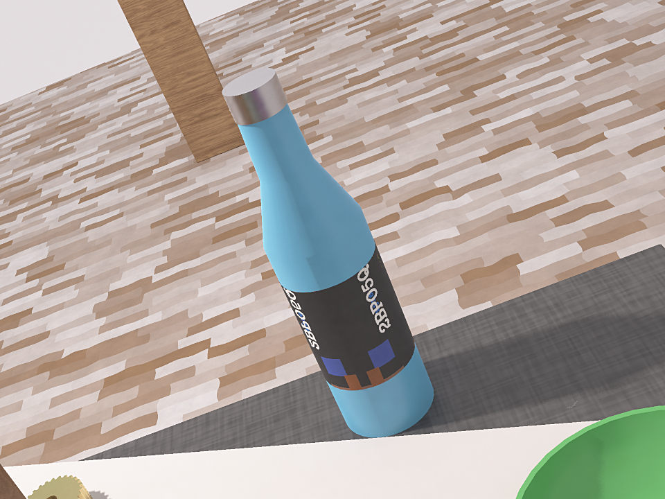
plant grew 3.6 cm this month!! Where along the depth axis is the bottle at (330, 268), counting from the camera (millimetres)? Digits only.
511

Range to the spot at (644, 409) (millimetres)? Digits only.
467

